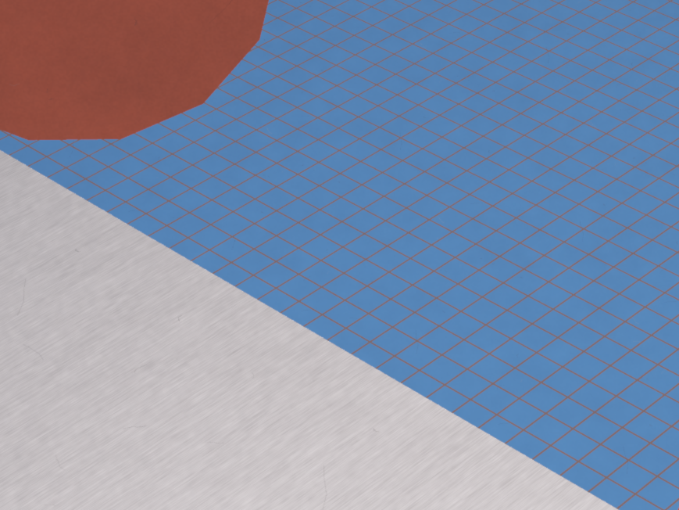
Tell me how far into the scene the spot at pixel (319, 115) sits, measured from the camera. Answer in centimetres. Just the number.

302.5

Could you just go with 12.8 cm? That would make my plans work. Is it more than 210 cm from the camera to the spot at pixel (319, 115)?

Yes.

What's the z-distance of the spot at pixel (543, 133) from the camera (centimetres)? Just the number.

298.1

